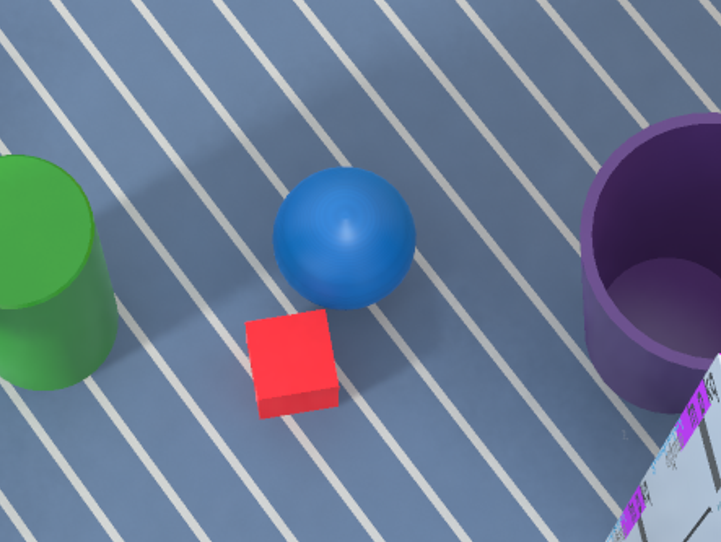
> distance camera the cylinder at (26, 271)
0.605 m.
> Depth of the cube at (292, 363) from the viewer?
0.661 m.
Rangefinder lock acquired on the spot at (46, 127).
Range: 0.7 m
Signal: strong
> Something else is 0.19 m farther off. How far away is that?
0.89 m.
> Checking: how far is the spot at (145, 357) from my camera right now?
0.68 m.
